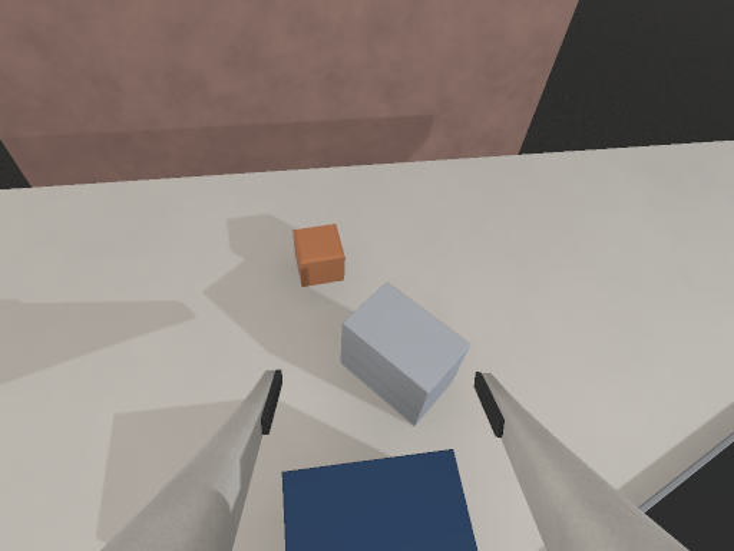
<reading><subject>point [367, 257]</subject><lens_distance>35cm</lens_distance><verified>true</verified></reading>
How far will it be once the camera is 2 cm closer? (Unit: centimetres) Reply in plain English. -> That would be 33 cm.
